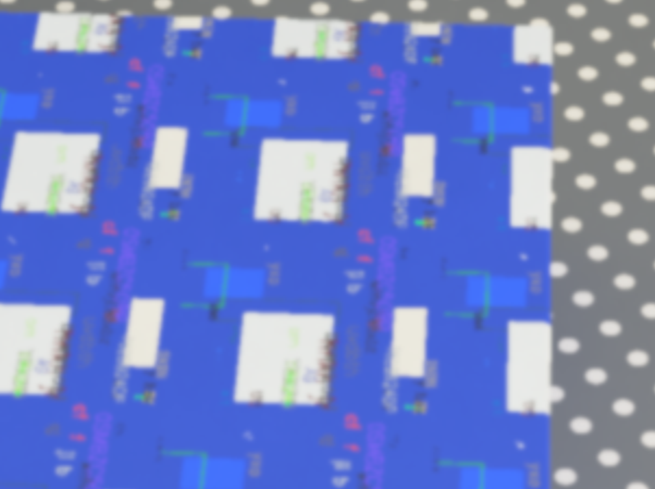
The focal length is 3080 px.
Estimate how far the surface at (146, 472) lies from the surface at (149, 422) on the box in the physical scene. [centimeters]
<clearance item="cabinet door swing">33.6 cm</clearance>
about 1.3 cm

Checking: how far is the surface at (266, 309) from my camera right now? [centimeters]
about 62.2 cm

